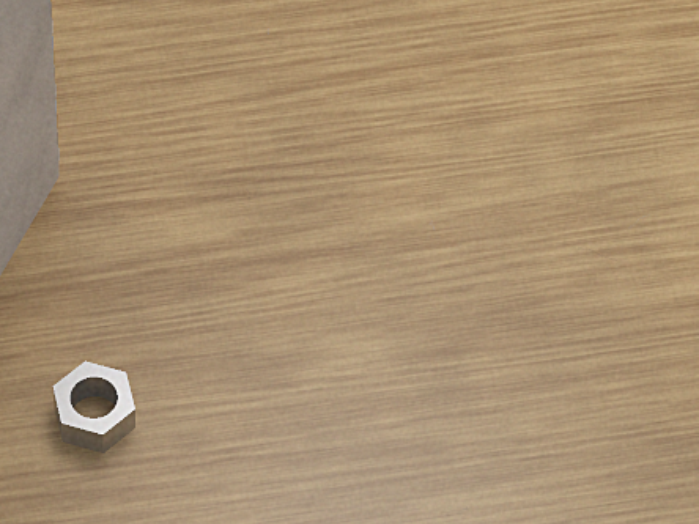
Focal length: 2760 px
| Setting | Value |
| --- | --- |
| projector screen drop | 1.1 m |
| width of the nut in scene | 0.033 m. |
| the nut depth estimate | 1.192 m. |
